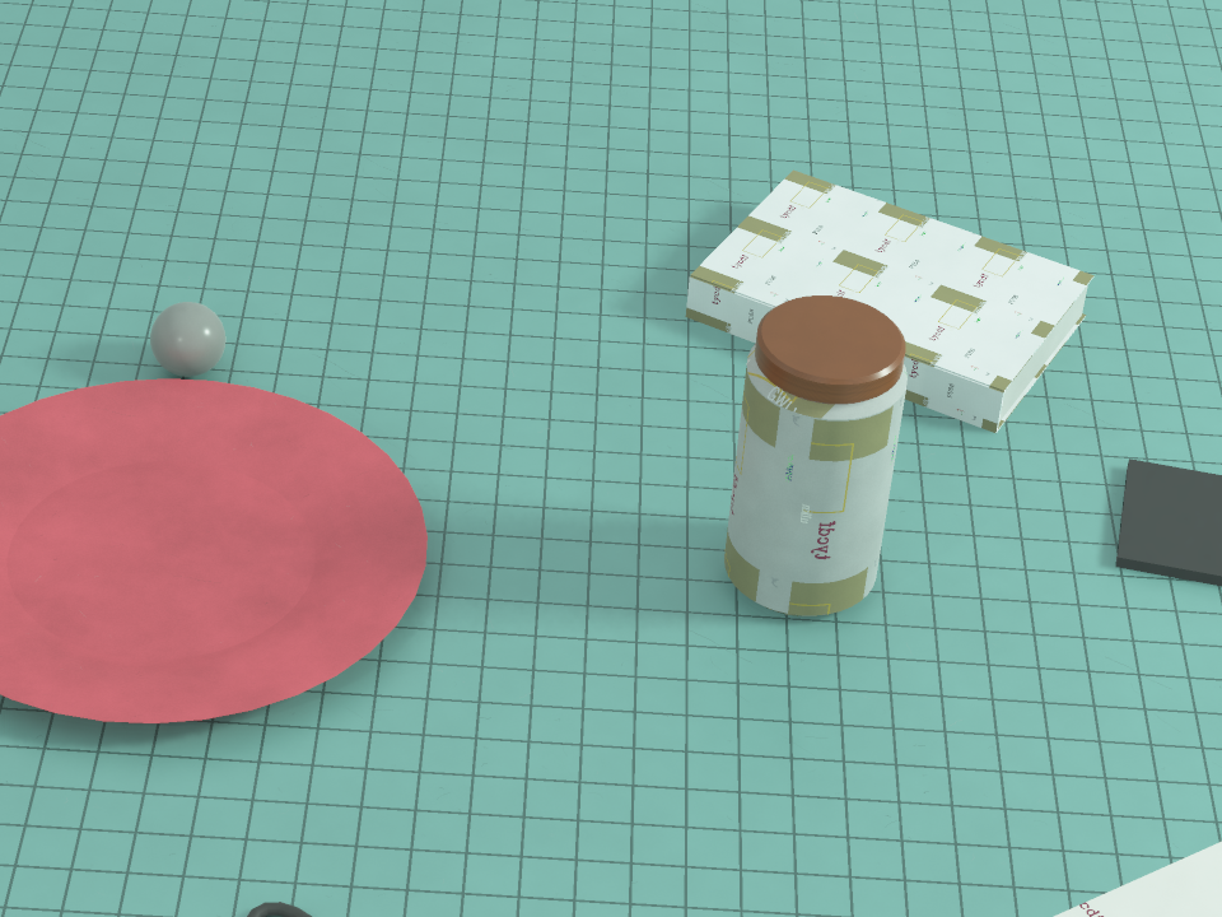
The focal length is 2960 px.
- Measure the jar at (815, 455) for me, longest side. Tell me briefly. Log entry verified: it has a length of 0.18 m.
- The overall length of the jar at (815, 455) works out to 0.18 m.
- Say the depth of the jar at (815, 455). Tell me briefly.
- The jar at (815, 455) sits 1.58 m from the camera.
